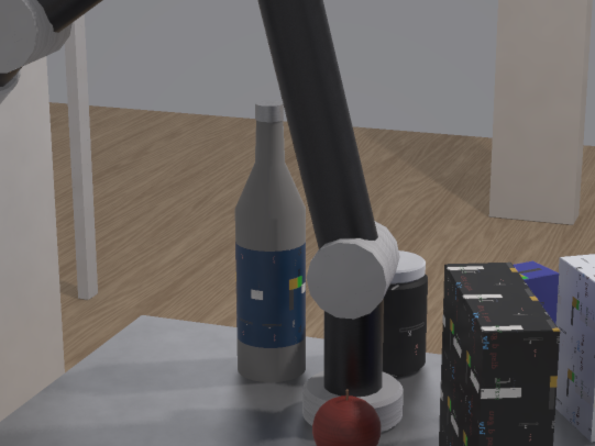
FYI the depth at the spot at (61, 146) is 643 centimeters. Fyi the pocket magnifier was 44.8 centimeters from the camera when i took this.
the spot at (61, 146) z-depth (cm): 643
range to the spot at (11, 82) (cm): 144.5
